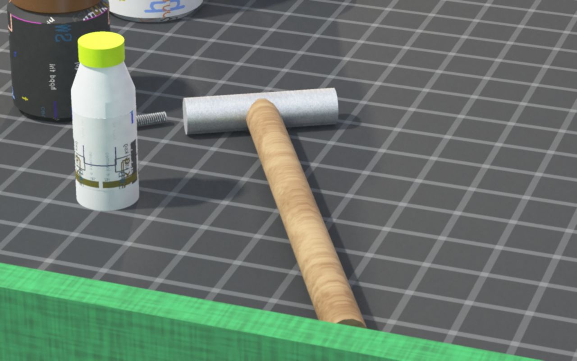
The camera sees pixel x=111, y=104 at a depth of 1275 mm.
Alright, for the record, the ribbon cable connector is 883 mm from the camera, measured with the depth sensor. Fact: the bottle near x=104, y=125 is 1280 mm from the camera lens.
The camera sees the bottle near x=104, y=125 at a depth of 1280 mm.
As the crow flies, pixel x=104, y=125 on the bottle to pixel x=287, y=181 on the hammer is 126 mm.
